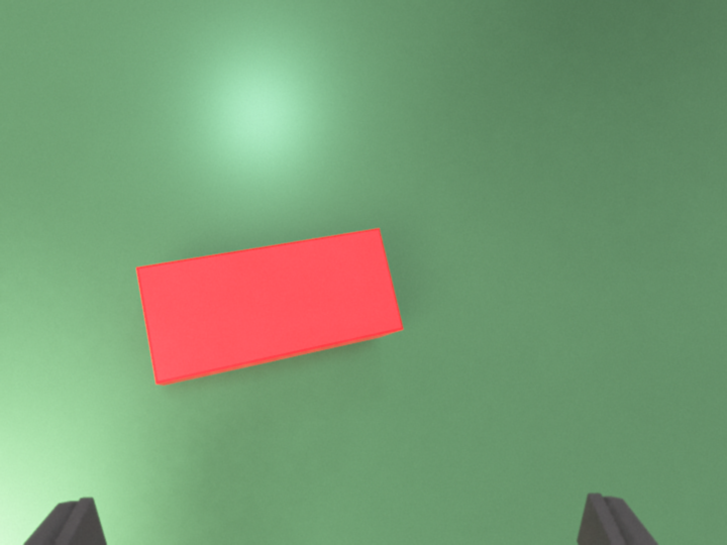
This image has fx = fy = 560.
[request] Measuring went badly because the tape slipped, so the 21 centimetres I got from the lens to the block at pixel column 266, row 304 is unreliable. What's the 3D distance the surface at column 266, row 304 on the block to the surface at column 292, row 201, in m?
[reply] 0.075 metres
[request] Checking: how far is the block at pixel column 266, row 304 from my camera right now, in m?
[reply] 0.239 metres
